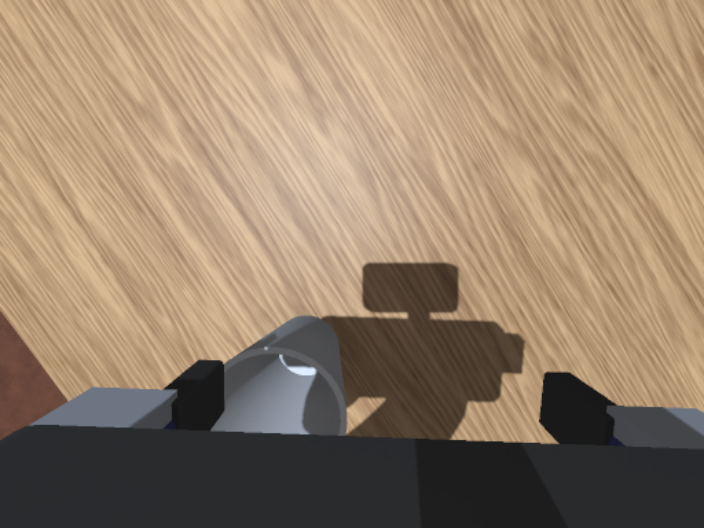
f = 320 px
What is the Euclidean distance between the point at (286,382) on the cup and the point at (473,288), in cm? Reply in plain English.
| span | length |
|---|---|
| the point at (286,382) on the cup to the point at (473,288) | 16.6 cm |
It comes to 16.6 cm.
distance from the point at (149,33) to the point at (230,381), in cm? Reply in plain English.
I get 26.4 cm.
